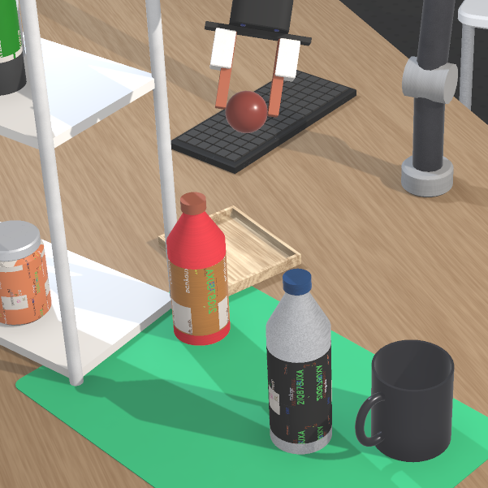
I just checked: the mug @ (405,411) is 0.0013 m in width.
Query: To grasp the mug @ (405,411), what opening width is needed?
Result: It looks closer to 0.09 m, so I'd double-check that 0.0013 m.
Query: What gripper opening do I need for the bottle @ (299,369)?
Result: 0.07 m
